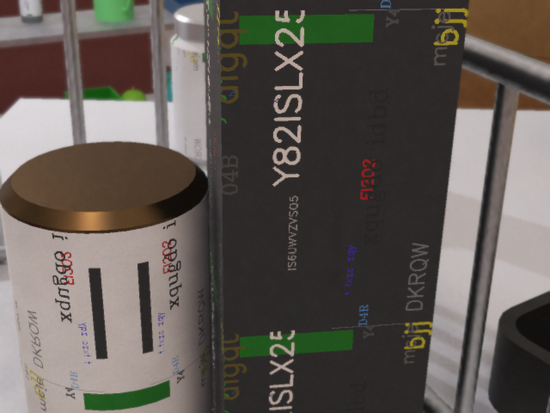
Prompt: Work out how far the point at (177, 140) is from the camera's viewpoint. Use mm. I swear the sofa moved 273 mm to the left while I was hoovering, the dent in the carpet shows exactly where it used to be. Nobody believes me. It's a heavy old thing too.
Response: About 602 mm

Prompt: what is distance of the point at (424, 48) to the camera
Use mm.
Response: About 232 mm

